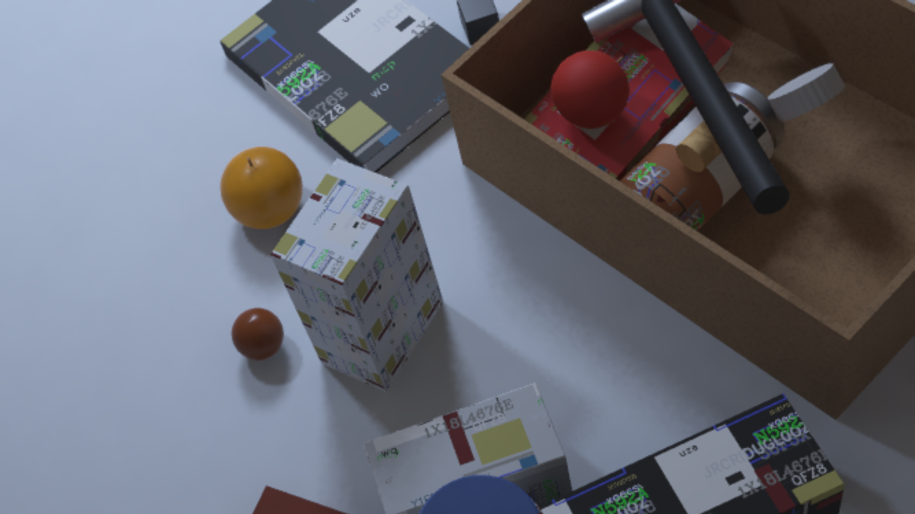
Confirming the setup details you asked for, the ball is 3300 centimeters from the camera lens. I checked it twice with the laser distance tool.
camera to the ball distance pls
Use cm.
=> That 3300 centimeters doesn't fit this picture. I'd estimate 116.2 centimeters.
